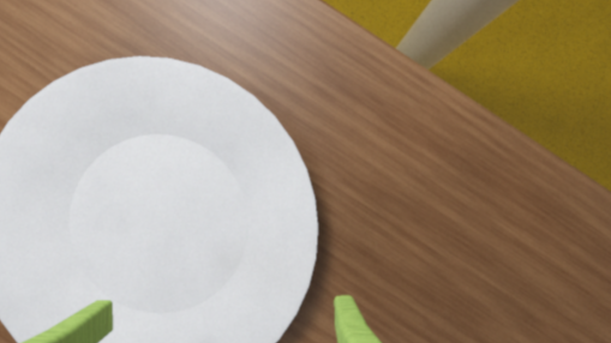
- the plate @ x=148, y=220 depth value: 0.2 m
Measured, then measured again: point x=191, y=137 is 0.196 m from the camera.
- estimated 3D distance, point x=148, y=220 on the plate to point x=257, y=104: 0.091 m
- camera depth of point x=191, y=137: 0.196 m
